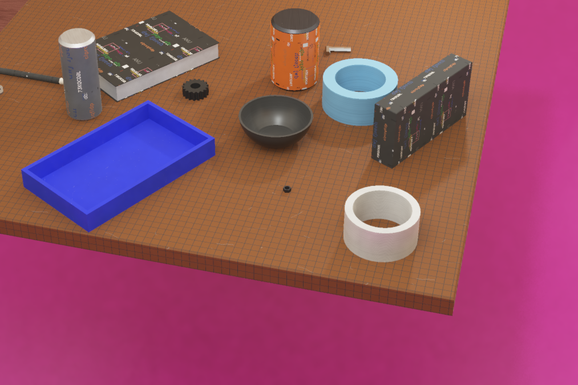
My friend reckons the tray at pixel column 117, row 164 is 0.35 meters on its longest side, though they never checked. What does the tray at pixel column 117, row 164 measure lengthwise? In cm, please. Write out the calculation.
Distance from the camera ≈ 160.6 cm
Edge pixels: (49, 204), (192, 125)
Apparent size = sqrt((192 - 49)^2 + (204 - 125)^2) = 163 px
Focal length ≈ 1150 px
True size = distance from the camera * apparent size / focal length = 160.6 * 163 / 1150 = 22.8 cm
